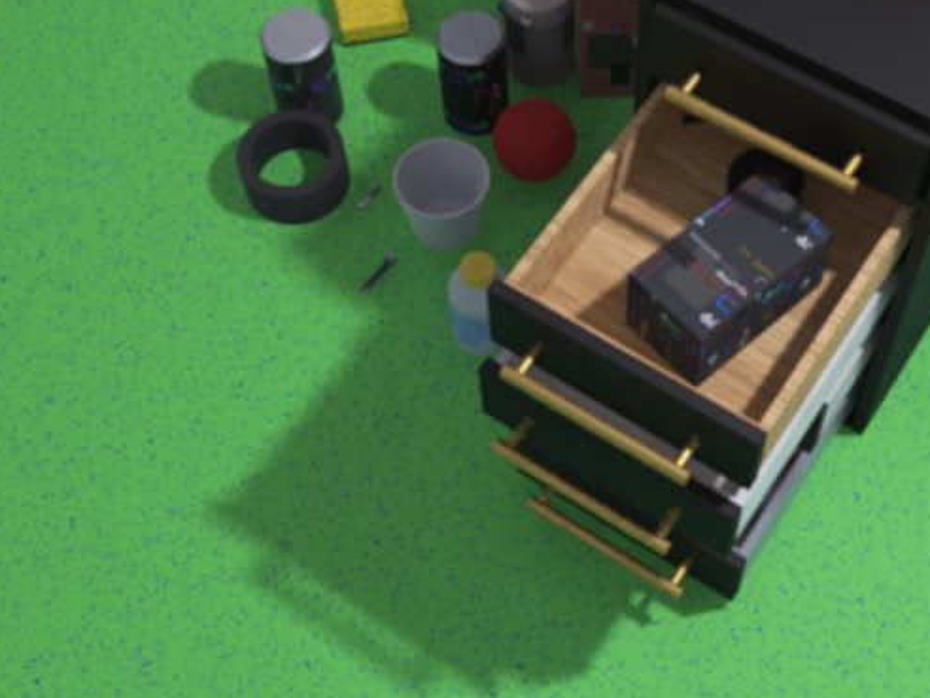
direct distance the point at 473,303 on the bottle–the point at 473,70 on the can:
9.4 inches
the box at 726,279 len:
5.7 inches
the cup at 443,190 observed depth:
61.9 inches
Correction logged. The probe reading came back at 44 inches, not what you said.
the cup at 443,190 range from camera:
44 inches
